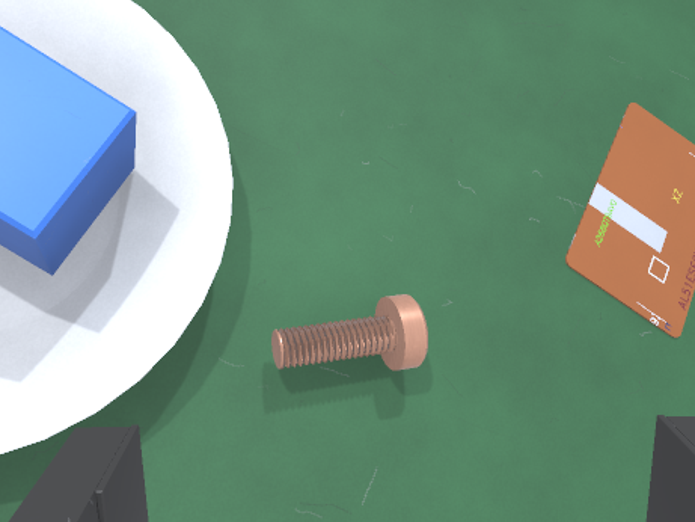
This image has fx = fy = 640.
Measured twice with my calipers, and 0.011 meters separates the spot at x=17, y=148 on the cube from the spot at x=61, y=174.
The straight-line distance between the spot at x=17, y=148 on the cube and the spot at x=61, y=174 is 0.011 meters.
